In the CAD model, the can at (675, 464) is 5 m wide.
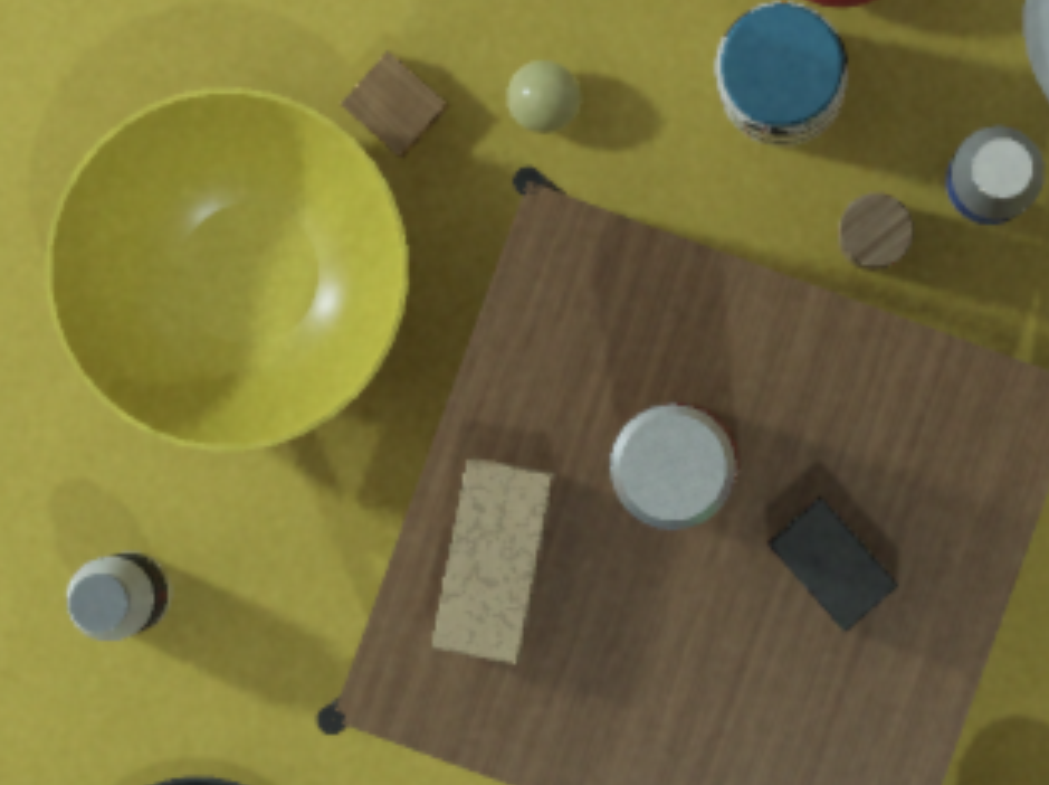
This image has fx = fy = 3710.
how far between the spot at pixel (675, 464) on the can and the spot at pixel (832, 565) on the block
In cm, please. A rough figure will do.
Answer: 13 centimetres.
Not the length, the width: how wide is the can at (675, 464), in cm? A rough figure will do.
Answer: I think there's been a mix-up: it looks like 5 centimetres, not 5 m.
